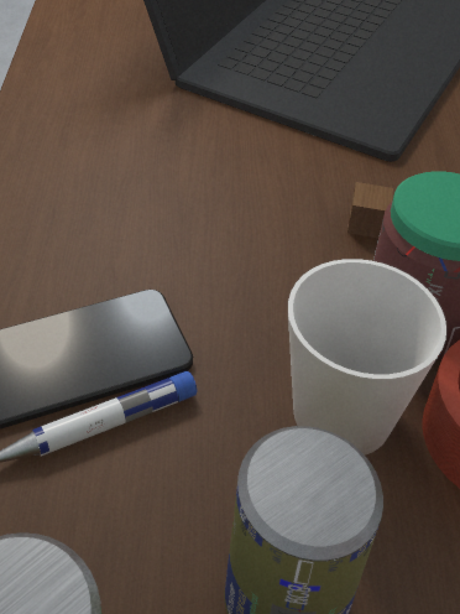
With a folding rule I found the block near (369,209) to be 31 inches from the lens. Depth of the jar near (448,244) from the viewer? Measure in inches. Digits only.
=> 24.3
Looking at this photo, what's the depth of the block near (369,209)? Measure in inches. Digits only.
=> 31
